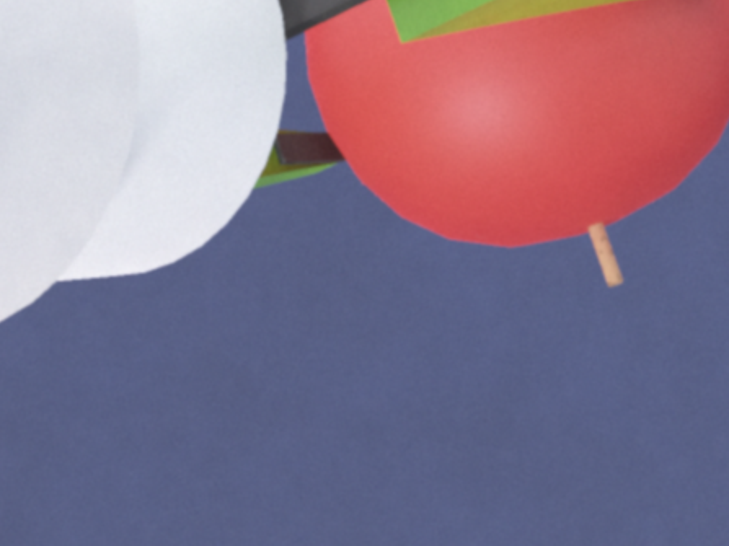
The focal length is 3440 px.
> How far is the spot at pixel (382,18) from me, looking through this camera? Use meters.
Around 0.535 m
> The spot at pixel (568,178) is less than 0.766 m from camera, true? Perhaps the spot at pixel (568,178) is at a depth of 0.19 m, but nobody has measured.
Yes
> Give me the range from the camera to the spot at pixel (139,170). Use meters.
Around 0.421 m
